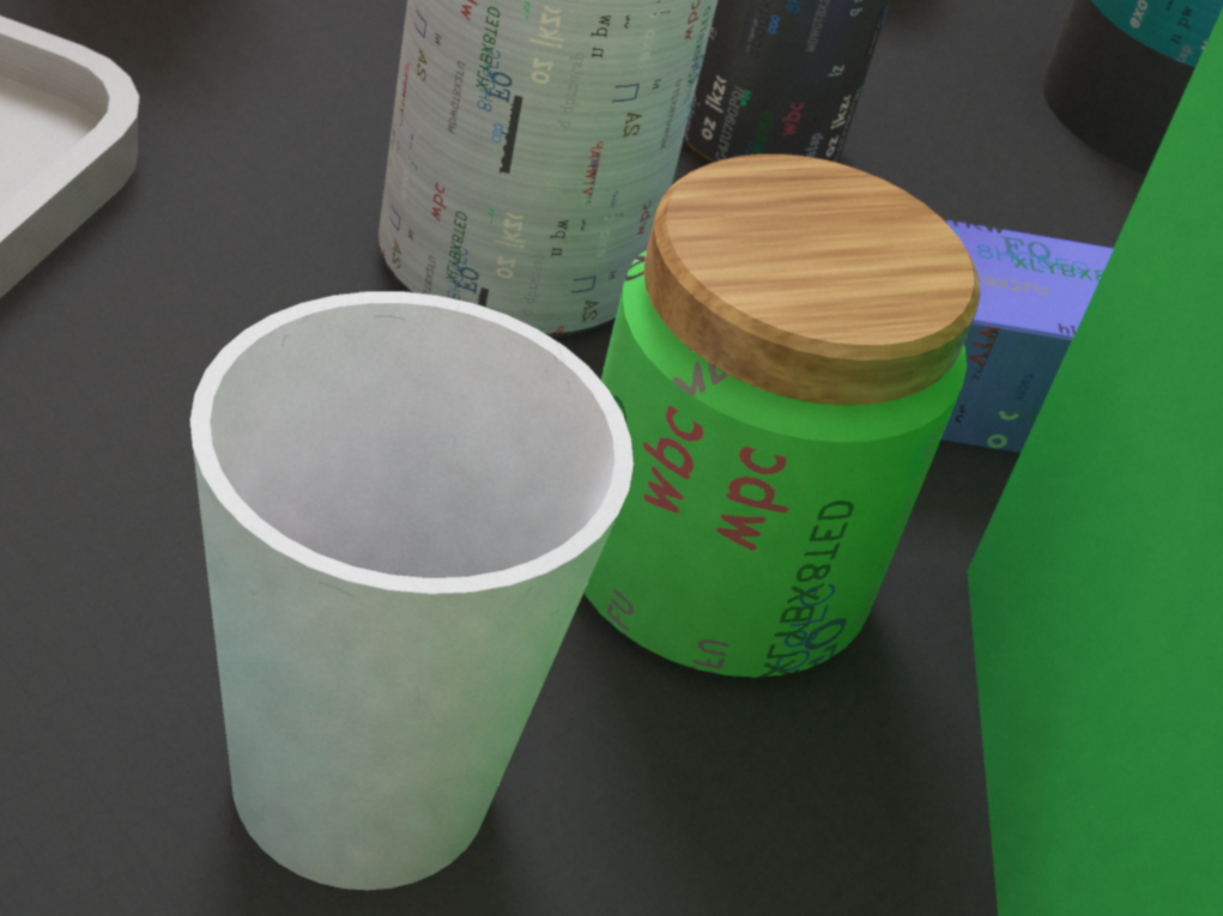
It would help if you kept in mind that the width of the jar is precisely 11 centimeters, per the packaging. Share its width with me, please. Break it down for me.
Real size = 11.0 cm (from the question)
So the width is 11.0 cm.
